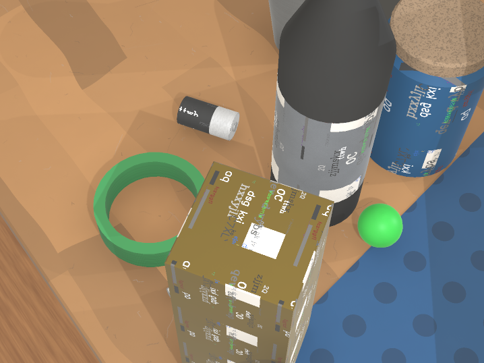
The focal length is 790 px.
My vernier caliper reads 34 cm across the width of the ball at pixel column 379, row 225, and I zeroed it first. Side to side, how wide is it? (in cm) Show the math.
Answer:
34 cm can't be right, so I'll go by the picture.
Distance from the camera ≈ 62.1 cm
Edge pixels: (364, 209), (395, 241)
Apparent size = √((395 − 364)² + (241 − 209)²) = 45 px
Real size = distance from the camera × apparent size / focal length = 62.1 × 45 / 790 = 3.5 cm
